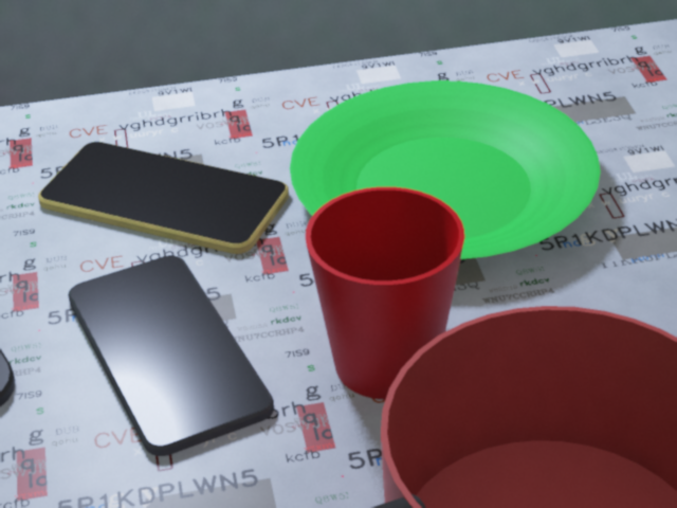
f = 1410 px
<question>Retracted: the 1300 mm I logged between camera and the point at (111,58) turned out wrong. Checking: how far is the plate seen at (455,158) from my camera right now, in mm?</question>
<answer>968 mm</answer>
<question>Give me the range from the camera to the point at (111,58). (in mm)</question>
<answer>1285 mm</answer>
